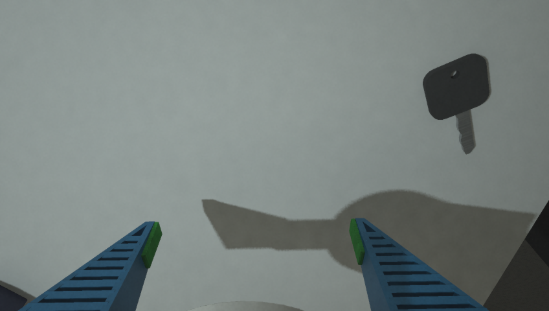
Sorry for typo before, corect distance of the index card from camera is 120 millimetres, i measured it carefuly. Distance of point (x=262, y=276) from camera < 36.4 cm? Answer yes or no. yes
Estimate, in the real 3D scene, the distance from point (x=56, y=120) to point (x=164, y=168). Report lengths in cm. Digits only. 5.6
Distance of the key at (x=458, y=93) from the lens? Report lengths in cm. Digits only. 15.1
